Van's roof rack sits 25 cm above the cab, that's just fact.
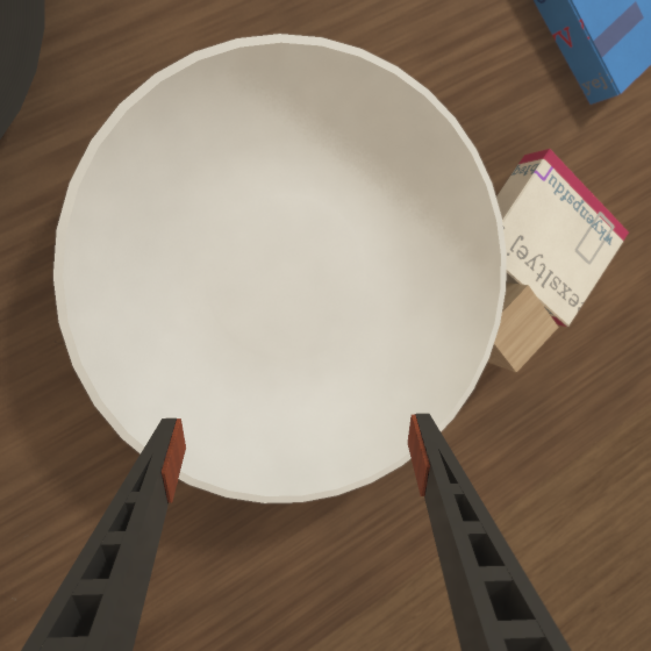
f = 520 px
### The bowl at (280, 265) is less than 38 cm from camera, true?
Yes

